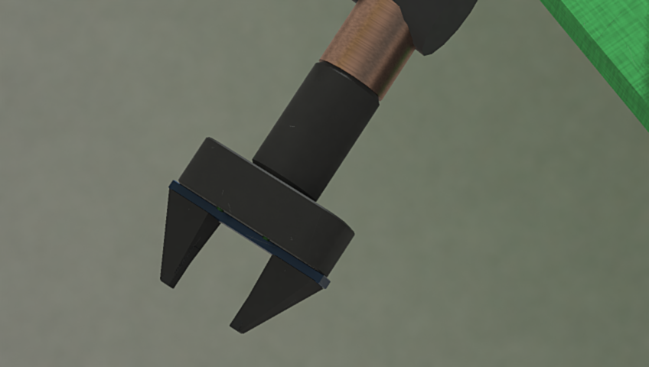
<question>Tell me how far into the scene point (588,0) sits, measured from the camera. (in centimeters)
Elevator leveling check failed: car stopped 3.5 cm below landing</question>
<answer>The depth of point (588,0) is 137 cm.</answer>
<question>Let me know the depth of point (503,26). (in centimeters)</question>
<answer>The camera is separated from point (503,26) by 226 cm.</answer>
